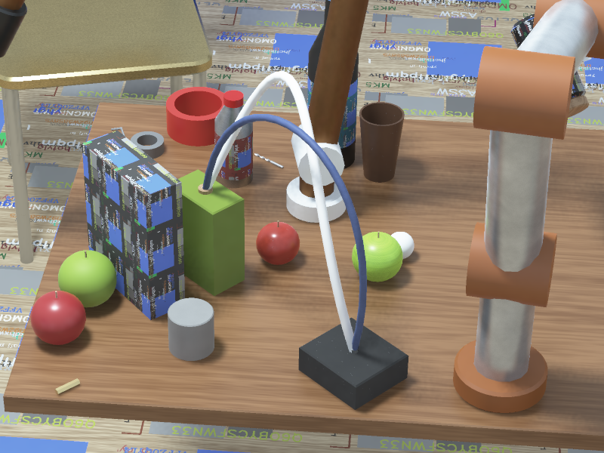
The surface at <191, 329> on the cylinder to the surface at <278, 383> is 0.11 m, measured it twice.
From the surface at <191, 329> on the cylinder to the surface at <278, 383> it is 0.11 m.
